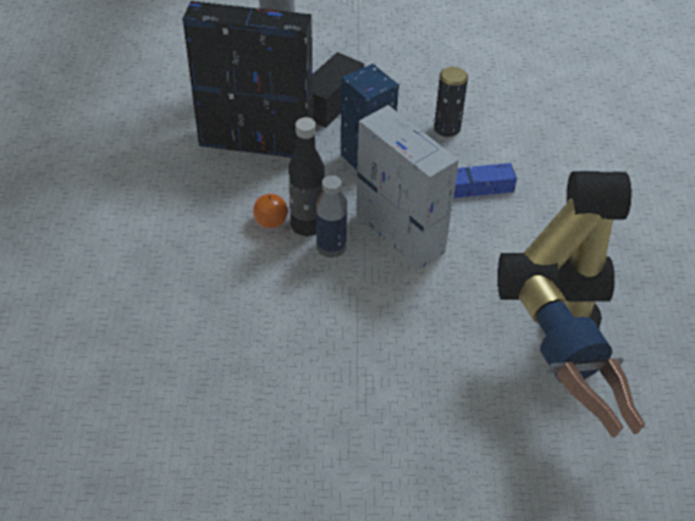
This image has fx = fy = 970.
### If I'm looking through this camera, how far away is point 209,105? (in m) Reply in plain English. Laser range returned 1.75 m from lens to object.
I'll go with the given 1.75 m.

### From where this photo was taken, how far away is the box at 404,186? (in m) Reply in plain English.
That's 1.55 m.

